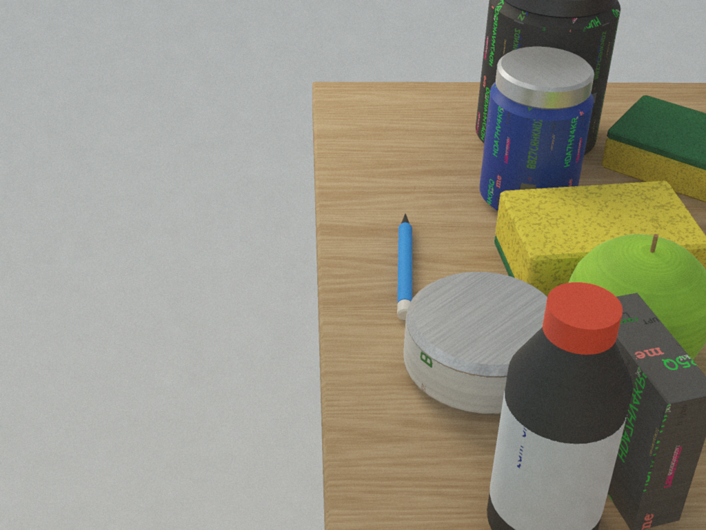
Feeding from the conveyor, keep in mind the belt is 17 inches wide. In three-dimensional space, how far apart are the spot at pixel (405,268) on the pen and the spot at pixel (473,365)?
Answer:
4.7 inches
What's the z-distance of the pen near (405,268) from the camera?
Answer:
25.4 inches
